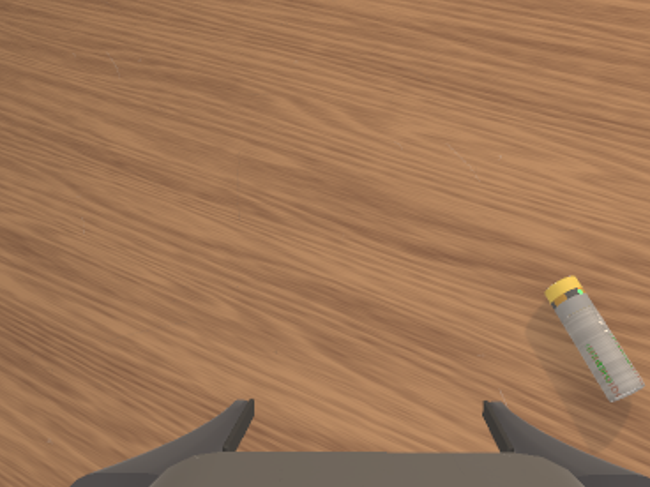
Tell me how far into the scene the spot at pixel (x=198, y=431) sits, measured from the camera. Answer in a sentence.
The spot at pixel (x=198, y=431) has a depth from the camera of 13.7 centimetres.
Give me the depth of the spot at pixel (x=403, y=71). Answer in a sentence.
In camera coordinates, the spot at pixel (x=403, y=71) has a depth of 29.8 centimetres.
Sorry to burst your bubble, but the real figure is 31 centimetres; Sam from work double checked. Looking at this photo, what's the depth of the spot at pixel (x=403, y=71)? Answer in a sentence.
Seen from the camera, the spot at pixel (x=403, y=71) lies at a depth of 31 centimetres.
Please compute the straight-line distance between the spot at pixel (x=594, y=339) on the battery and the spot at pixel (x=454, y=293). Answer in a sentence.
Between the spot at pixel (x=594, y=339) on the battery and the spot at pixel (x=454, y=293), the distance is 6.3 centimetres.
